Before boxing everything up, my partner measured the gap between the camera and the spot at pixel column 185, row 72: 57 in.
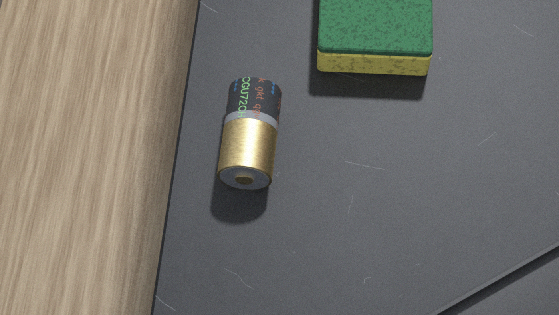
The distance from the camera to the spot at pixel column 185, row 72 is 57 in.
